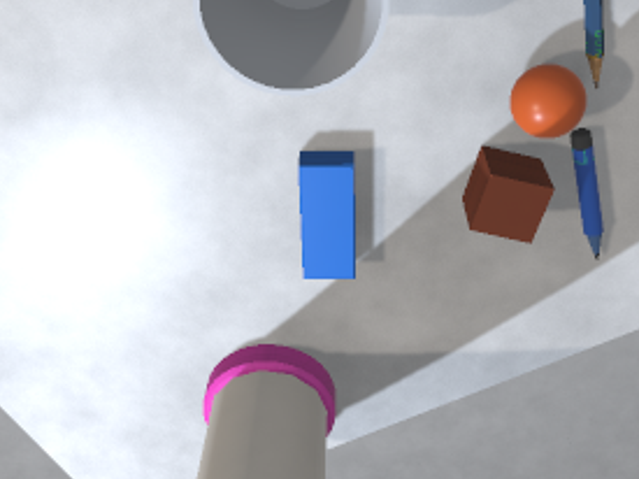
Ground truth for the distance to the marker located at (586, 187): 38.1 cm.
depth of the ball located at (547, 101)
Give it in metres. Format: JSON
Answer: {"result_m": 0.336}
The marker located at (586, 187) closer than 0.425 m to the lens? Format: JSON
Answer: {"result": true}
